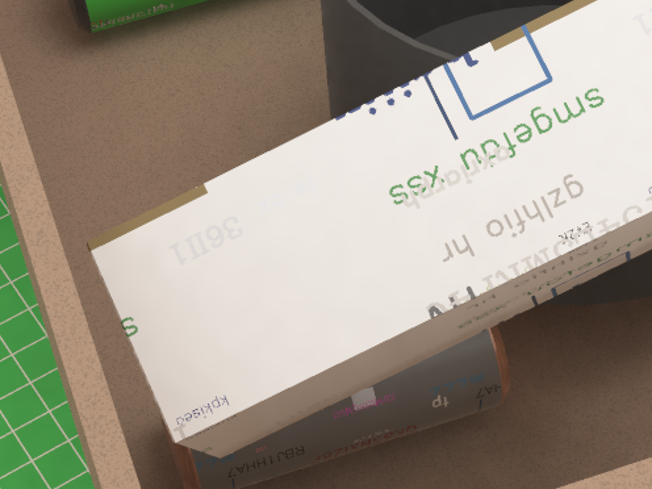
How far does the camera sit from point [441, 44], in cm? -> 91.5
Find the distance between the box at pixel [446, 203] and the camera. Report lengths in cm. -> 64.6
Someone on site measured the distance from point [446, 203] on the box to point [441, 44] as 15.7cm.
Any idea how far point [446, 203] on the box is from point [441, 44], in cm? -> 15.7
